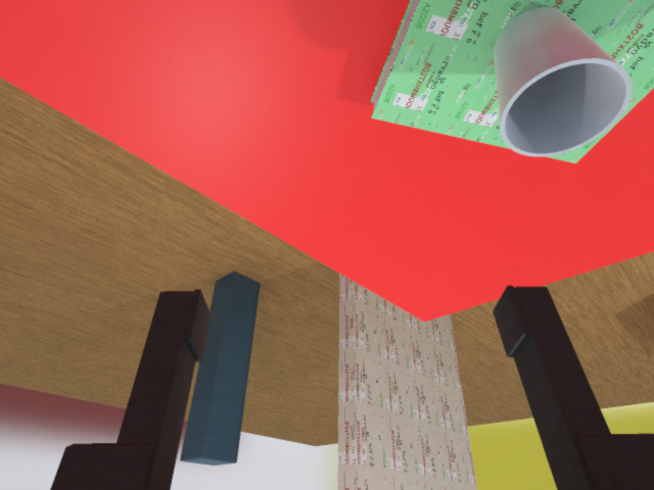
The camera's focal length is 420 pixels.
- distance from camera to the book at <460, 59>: 31.8 cm
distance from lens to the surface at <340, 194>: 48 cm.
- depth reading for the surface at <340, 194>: 48 cm
